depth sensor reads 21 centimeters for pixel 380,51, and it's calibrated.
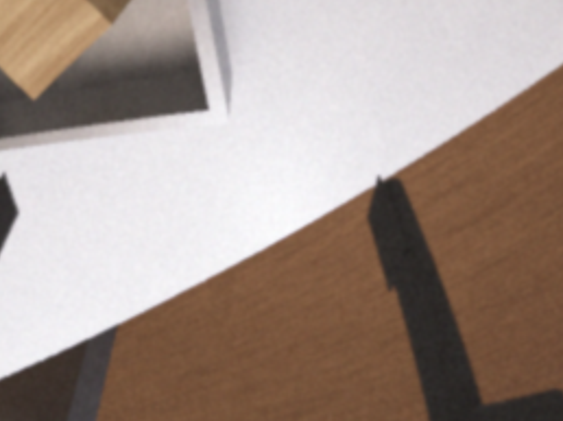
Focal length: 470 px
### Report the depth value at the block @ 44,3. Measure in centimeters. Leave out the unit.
13.6

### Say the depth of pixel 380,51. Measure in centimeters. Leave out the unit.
21

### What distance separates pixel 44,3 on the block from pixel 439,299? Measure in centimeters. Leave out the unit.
15.3

